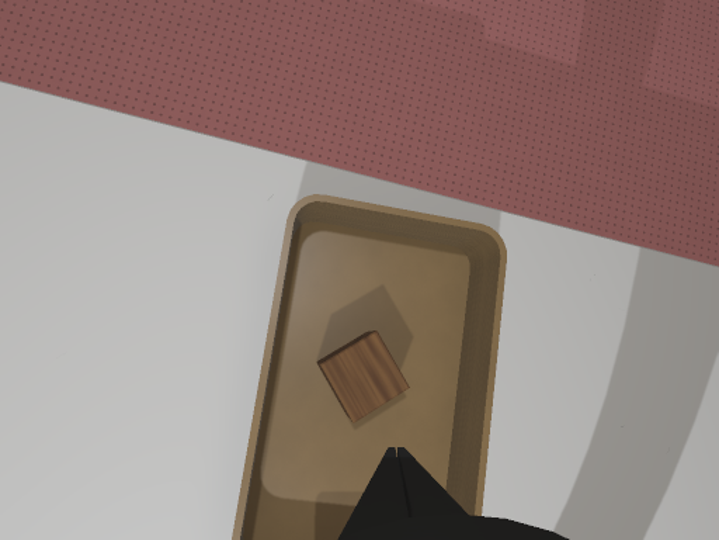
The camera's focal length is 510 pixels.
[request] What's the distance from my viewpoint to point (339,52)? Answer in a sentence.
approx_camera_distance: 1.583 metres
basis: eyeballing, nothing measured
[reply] The camera is separated from point (339,52) by 1.343 metres.
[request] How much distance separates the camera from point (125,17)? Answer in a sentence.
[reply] The z-distance from the camera to point (125,17) is 1.271 metres.
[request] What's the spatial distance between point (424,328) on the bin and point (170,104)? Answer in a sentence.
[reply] The Euclidean distance from point (424,328) on the bin to point (170,104) measures 1.05 metres.
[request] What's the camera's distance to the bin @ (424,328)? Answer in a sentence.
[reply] Seen from the camera, the bin @ (424,328) lies at a depth of 0.478 metres.
